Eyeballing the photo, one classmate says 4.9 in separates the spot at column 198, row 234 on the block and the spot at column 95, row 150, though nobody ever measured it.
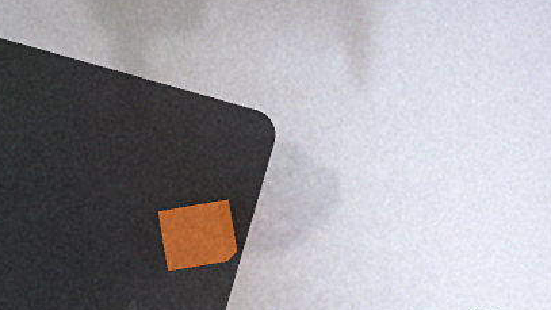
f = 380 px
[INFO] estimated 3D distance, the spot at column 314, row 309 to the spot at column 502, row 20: 9.1 in.
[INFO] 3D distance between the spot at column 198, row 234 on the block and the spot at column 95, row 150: 4.1 in.
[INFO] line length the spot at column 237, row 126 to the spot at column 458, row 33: 6.3 in.
